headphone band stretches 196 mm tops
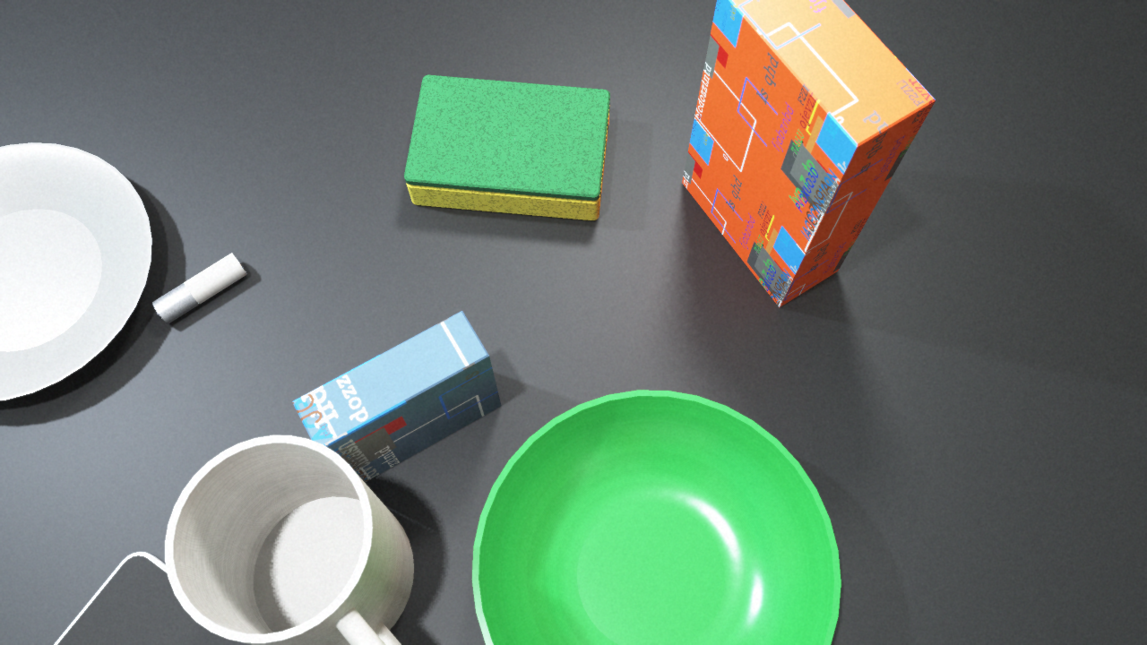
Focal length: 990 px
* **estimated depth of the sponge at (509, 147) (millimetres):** 553
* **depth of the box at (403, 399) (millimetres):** 447
